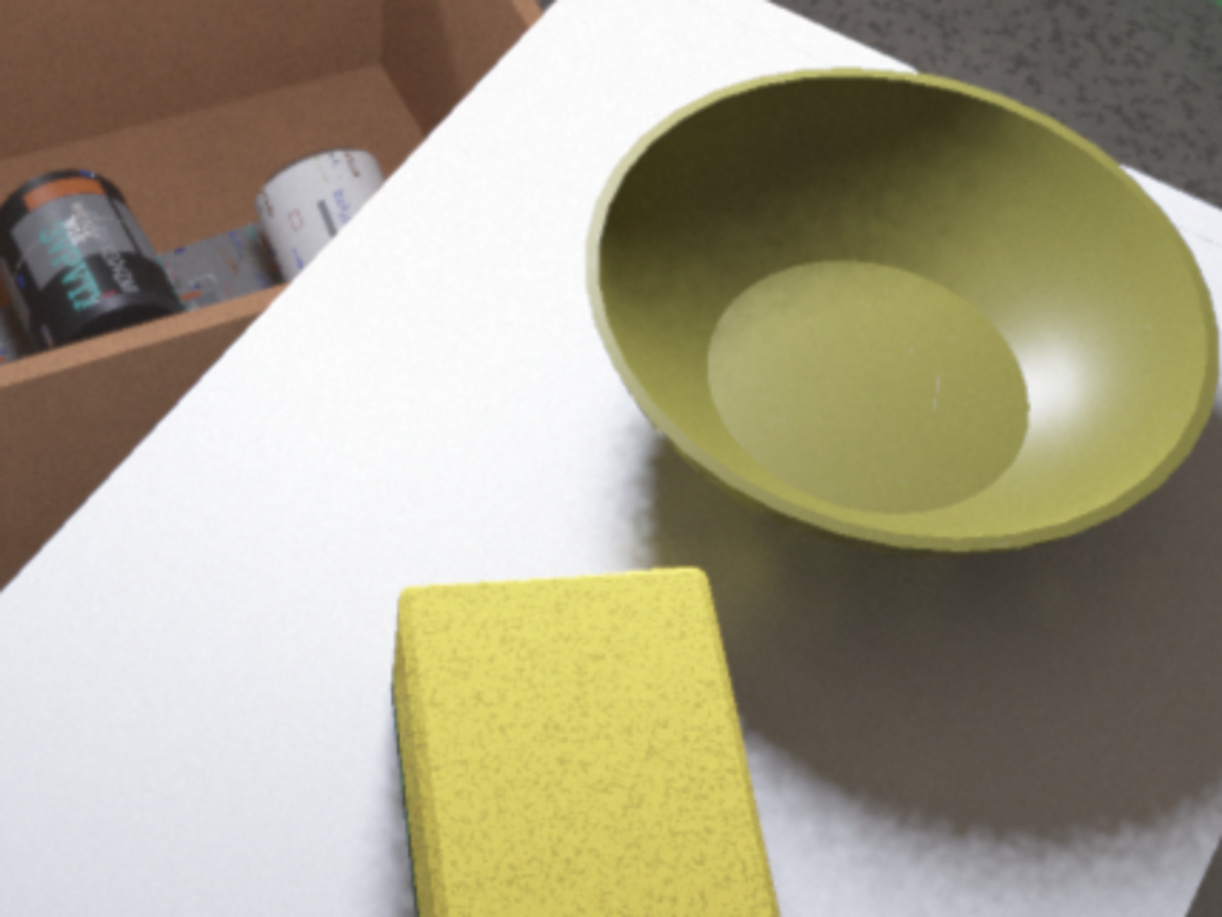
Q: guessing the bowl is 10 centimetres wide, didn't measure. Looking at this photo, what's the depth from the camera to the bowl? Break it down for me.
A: Real size ≈ 13.0 cm
Opposite edges: (585, 235), (1214, 392)
Apparent size = √((1214 - 585)² + (392 - 235)²) = 648 px
Focal length ≈ 2180 px
Depth = focal length × real size / apparent size = 2180 × 13.0 / 648 = 43.7 cm
